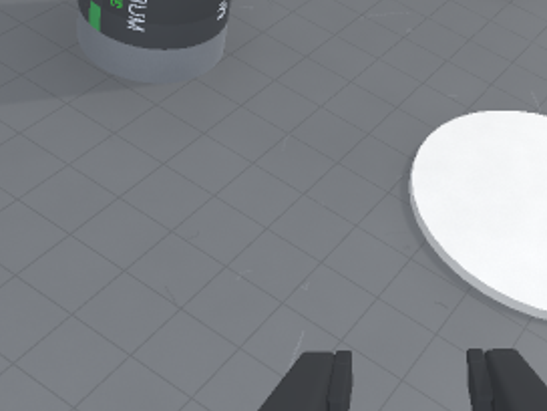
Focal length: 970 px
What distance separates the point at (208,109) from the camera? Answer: 34.2cm
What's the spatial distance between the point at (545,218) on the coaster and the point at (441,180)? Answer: 3.8cm
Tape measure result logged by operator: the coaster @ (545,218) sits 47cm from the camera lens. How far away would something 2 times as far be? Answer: 94cm
